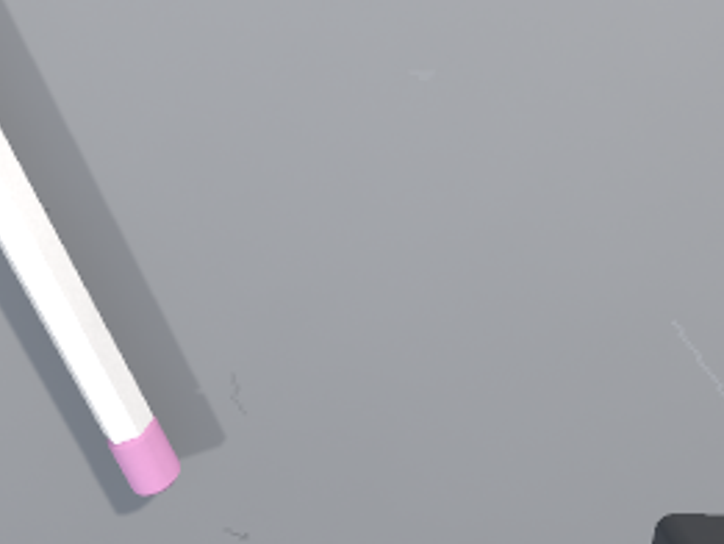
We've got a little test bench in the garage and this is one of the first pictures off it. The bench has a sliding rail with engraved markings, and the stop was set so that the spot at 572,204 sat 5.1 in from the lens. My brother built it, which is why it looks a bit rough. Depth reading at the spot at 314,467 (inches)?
Approximately 5.6 in
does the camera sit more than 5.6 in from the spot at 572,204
No
